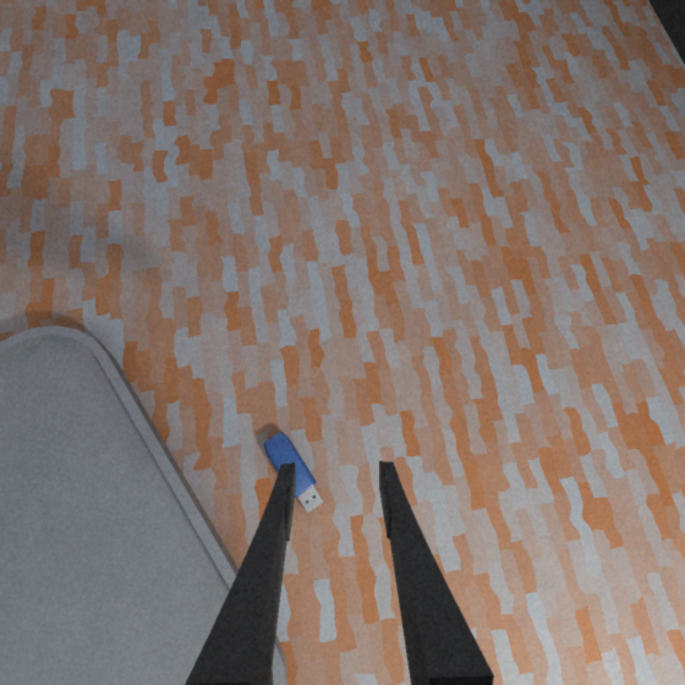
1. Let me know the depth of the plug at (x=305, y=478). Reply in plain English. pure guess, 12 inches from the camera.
The depth is 11 inches.
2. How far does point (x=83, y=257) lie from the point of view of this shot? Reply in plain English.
13 inches.
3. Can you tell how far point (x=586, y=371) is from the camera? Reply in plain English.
Somewhere near 12 inches.
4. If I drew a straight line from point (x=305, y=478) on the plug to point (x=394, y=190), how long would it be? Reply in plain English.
approx 10 inches
